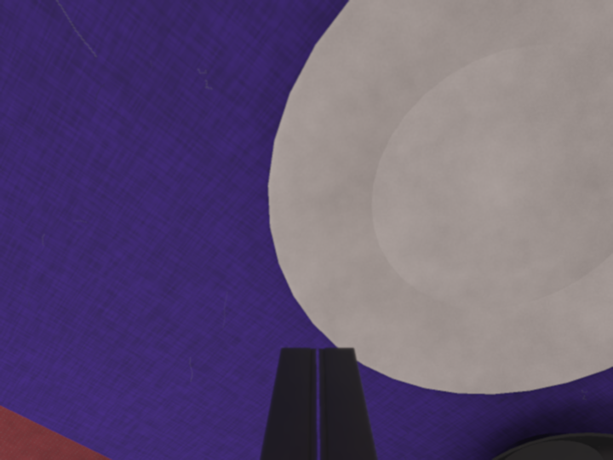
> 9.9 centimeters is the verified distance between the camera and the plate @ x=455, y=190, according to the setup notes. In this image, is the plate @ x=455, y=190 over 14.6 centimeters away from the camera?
no
